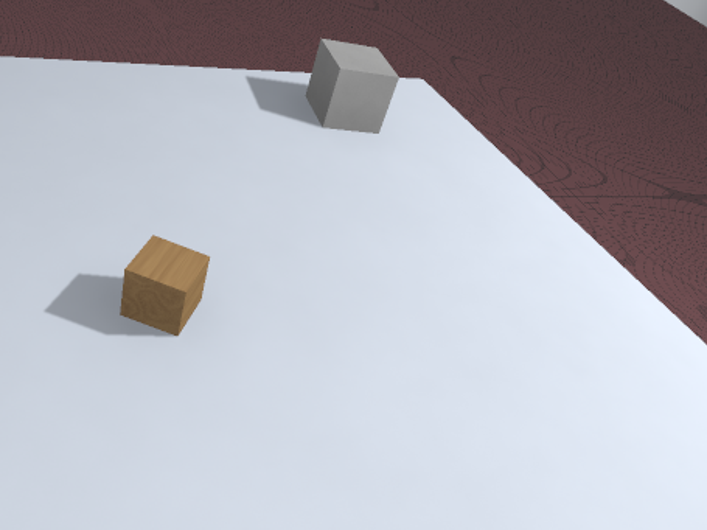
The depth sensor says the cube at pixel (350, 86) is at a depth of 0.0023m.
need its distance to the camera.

0.0023m can't be right. It looks like about 0.52m.

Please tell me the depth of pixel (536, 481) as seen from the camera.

0.32m.

